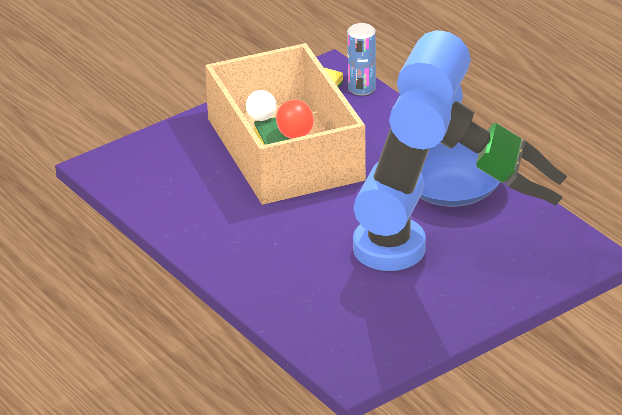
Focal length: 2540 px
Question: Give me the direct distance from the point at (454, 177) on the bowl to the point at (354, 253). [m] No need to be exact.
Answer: About 0.3 m.

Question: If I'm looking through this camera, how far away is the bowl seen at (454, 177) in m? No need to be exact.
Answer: About 4.6 m.

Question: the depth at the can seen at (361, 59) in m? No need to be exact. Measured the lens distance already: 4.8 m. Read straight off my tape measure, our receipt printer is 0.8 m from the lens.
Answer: 4.8 m.

